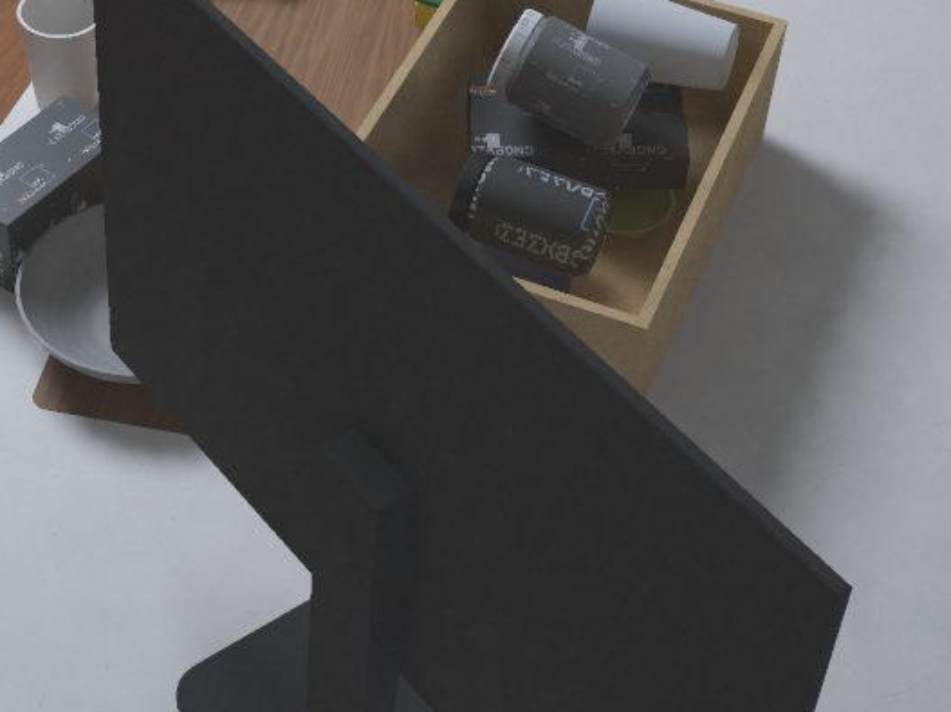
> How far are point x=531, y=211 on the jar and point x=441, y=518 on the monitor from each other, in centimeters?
Around 46.8 centimeters.
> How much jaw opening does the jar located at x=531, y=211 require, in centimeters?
Around 6.6 centimeters.
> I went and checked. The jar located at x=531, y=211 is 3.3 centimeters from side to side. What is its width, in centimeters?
3.3 centimeters.
